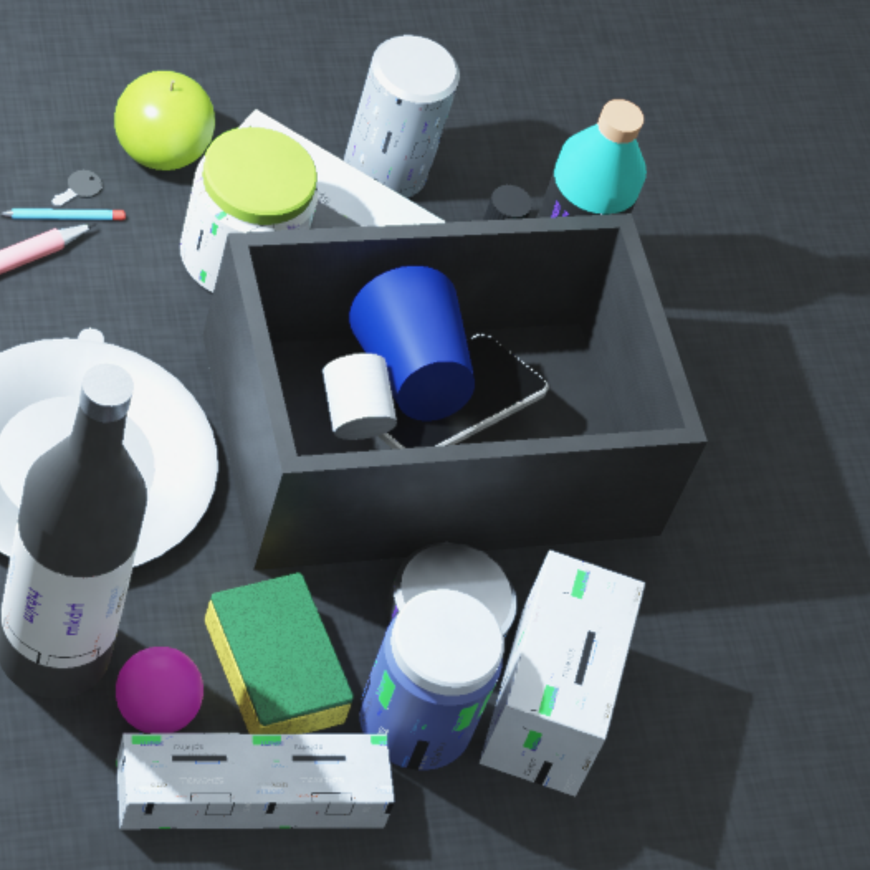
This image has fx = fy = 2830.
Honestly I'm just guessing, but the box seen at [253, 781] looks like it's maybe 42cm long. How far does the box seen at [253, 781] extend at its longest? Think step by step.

Depth: about 180.3 cm
Opposite edges: (118, 781), (391, 781)
Size in the image = 391 - 118 = 273 px
True size = depth * size in the image / focal length = 180.3 * 273 / 2830 = 17.4 cm
